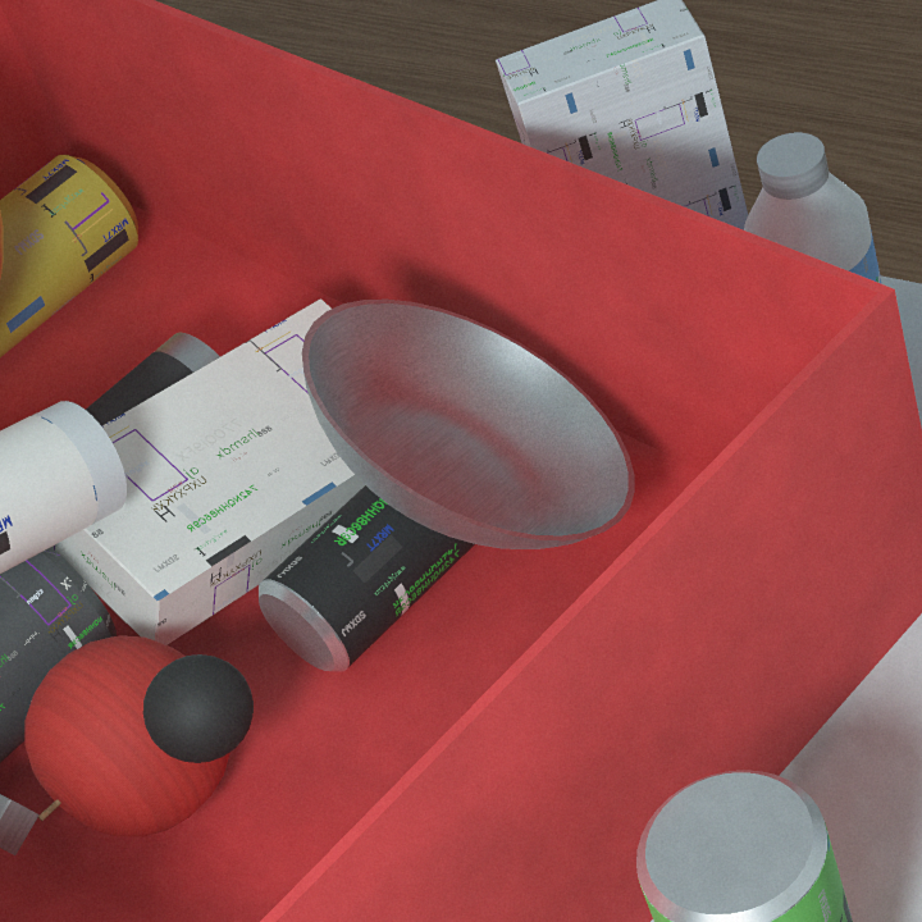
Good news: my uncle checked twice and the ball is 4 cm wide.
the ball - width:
4 cm.
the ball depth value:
91 cm.
